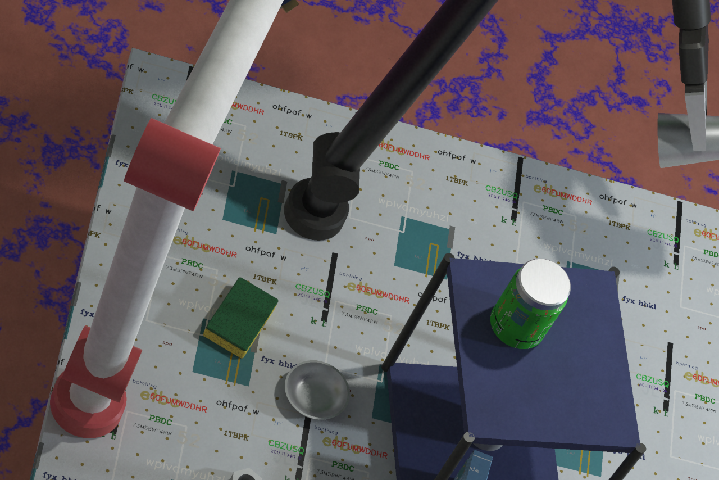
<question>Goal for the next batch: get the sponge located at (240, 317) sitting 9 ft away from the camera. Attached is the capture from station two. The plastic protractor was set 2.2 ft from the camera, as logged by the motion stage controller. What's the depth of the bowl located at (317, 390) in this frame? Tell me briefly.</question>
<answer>Somewhere near 10.9 ft.</answer>
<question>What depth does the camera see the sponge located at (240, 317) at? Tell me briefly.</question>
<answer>Maybe 10.9 ft.</answer>
